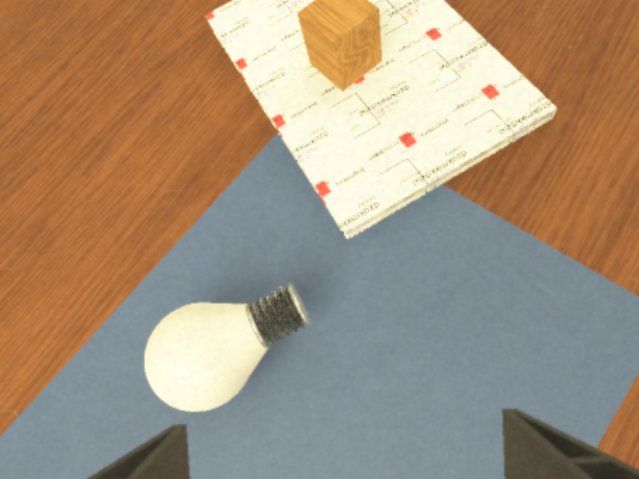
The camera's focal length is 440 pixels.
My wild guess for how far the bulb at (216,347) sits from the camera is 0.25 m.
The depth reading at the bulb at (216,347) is 0.21 m.
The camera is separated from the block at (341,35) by 0.259 m.
